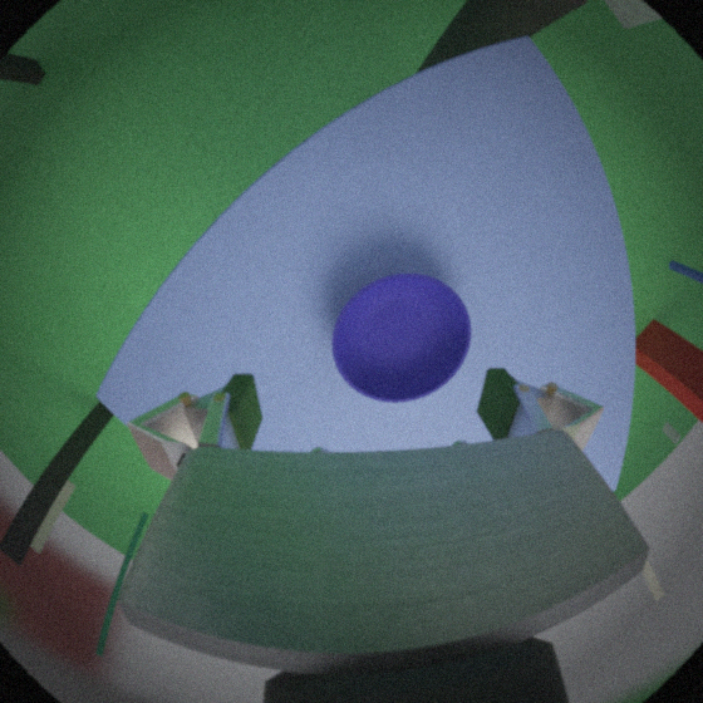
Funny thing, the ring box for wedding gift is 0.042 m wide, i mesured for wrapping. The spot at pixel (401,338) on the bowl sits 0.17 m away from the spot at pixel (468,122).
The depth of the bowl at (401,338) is 0.21 m.
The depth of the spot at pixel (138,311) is 0.807 m.
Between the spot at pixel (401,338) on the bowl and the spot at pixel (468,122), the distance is 0.17 m.
